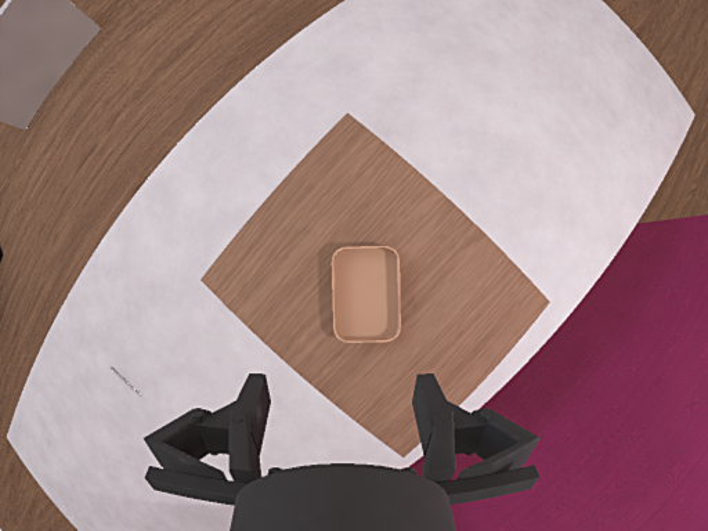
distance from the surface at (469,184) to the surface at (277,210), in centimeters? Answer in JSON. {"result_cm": 26.1}
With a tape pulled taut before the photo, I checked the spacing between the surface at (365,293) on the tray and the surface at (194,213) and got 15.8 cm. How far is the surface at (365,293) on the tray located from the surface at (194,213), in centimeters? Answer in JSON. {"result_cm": 15.8}
